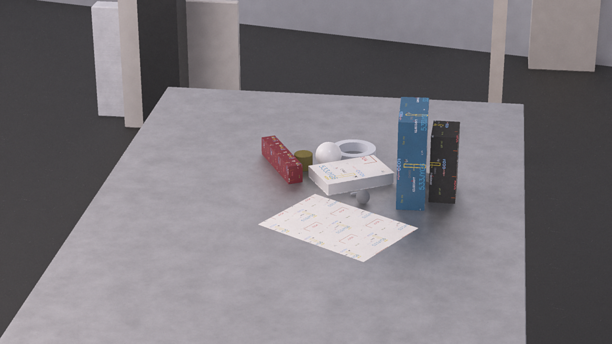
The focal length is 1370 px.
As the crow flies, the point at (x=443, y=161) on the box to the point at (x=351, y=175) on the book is 24 cm.
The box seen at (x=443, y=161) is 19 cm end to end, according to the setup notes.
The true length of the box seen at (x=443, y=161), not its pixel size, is 19 cm.
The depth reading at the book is 327 cm.
